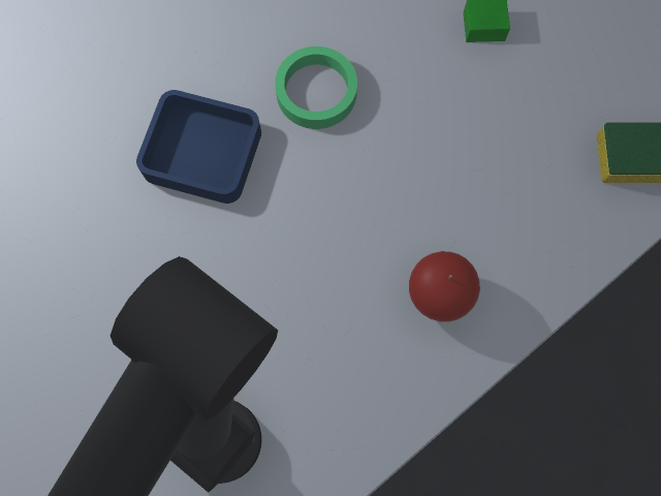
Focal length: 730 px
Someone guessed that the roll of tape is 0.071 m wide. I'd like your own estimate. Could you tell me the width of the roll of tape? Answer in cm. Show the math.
Distance from the camera ~ 86.7 cm
Edge pixels: (275, 87), (356, 87)
Size in the image = 356 - 275 = 81 px
Physical size = distance from the camera * size in the image / focal length = 86.7 * 81 / 730 = 9.6 cm
